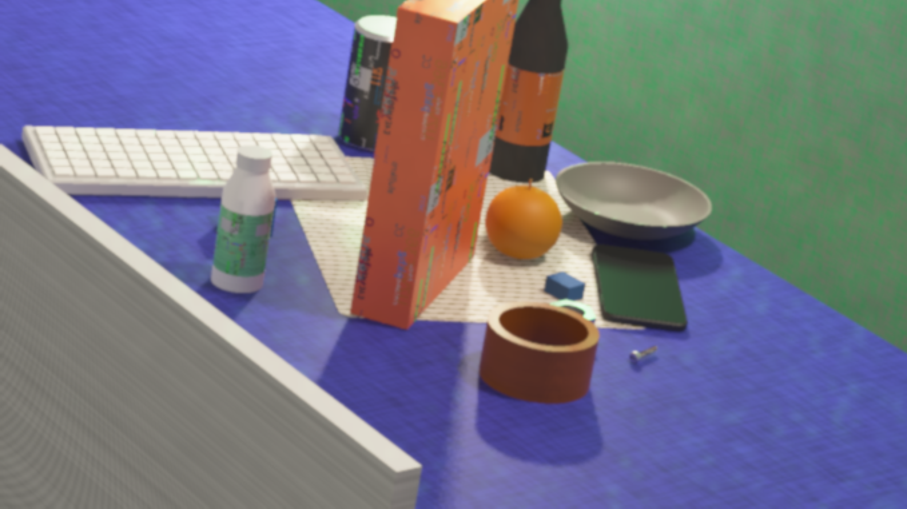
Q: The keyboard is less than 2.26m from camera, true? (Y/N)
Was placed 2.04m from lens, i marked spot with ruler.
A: Y
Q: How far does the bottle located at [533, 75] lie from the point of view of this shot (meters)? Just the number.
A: 2.12
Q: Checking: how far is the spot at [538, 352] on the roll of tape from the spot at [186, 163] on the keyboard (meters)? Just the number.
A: 0.38
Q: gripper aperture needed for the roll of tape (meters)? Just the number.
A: 0.07
